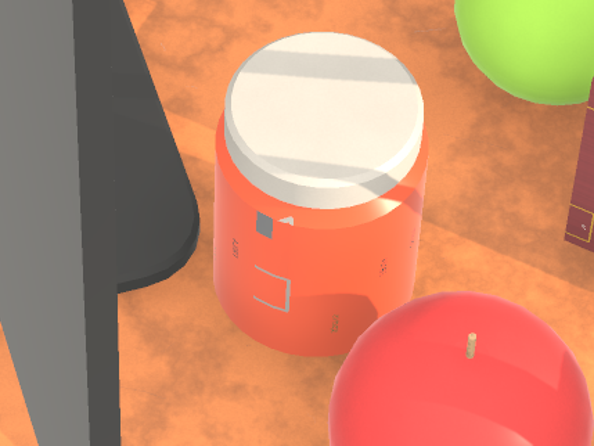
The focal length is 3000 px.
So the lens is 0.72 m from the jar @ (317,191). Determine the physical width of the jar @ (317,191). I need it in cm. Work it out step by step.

Distance from the camera = 72.0 cm (your figure)
Edge pixels: (215, 192), (423, 196)
Size in the image = sqrt((423 - 215)^2 + (196 - 192)^2) = 208 px
True size = distance from the camera * size in the image / focal length = 72.0 * 208 / 3000 = 5.0 cm
